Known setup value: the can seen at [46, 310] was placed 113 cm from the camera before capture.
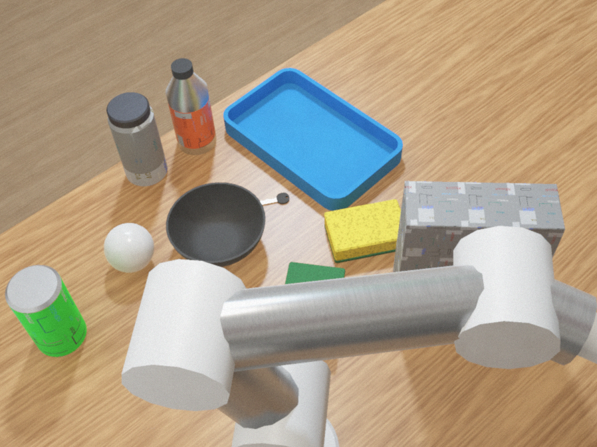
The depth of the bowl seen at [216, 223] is 139.4 cm.
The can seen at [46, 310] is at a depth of 113 cm.
